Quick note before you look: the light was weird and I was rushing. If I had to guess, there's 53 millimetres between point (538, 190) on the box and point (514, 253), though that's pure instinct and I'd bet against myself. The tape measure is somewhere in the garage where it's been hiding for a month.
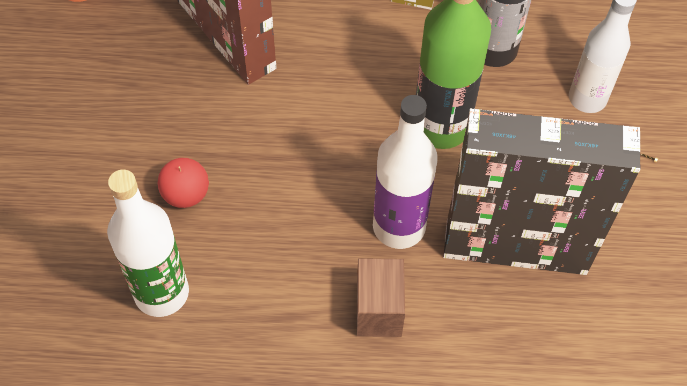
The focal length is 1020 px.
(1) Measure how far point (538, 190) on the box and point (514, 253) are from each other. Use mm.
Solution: 174 millimetres
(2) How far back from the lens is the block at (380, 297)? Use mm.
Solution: 1314 millimetres
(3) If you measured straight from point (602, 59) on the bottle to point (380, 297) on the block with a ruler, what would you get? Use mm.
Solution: 472 millimetres
